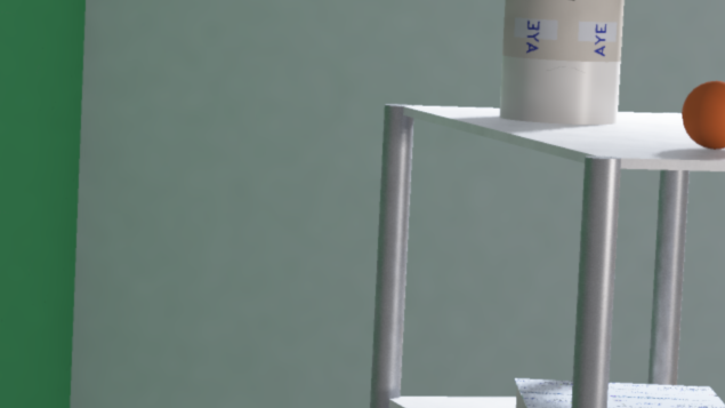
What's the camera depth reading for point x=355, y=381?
Around 18 feet.
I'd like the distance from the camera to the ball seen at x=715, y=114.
I'd estimate 6.4 feet.
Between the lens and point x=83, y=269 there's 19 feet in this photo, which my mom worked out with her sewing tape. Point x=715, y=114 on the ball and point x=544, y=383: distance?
It comes to 1 foot.
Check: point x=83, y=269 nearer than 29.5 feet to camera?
yes
